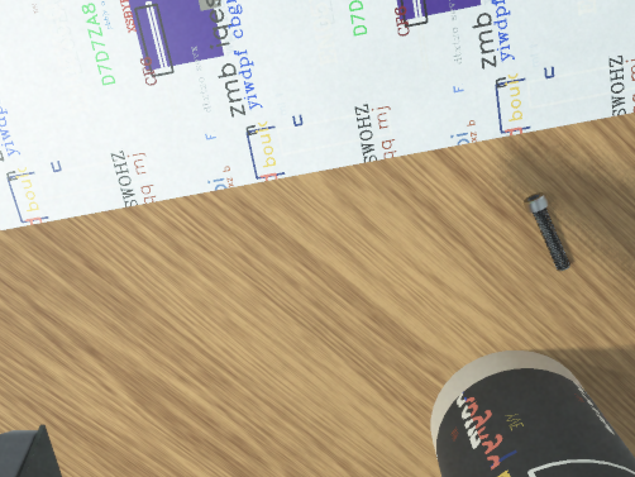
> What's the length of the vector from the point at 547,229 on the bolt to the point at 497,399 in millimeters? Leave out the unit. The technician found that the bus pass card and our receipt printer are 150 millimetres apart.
59
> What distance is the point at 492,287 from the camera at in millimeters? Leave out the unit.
250
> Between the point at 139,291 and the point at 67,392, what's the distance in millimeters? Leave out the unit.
49
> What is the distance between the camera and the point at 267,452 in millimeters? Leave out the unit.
268
